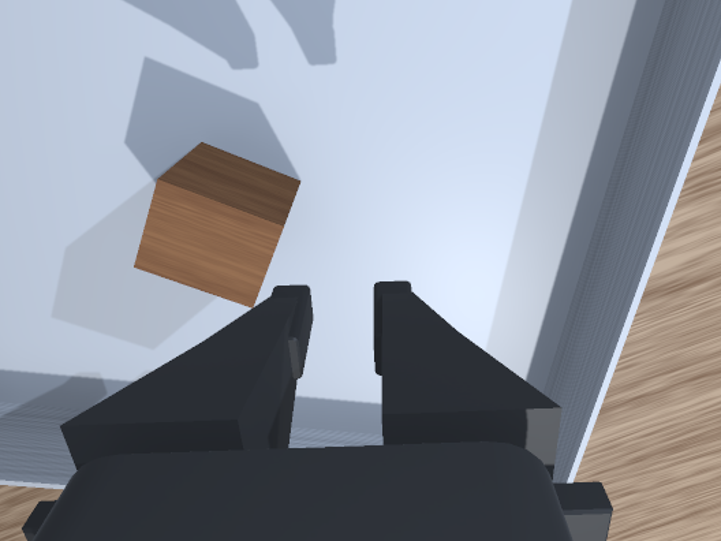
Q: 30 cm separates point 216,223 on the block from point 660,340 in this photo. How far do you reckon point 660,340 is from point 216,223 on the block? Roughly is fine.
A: 30 cm
